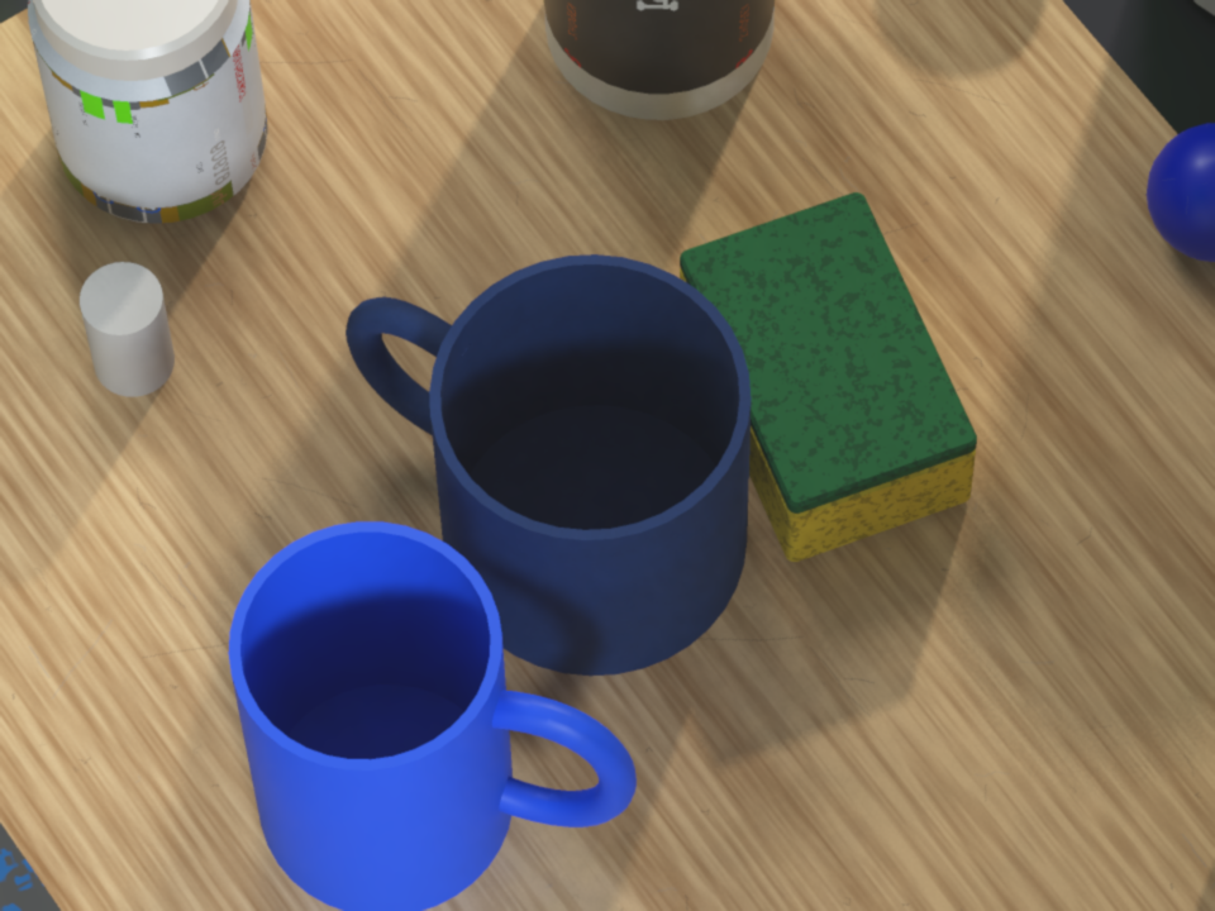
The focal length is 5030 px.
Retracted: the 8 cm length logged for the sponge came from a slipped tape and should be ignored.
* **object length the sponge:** 9 cm
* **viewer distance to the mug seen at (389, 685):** 139 cm
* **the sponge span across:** 5 cm
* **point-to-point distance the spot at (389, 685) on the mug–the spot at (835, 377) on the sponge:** 15 cm
